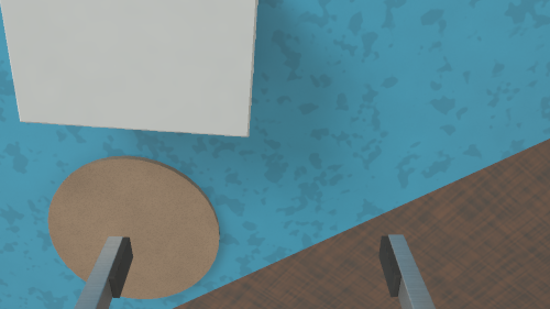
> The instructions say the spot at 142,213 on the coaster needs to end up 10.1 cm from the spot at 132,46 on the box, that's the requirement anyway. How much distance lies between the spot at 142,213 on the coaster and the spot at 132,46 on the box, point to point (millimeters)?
130 mm
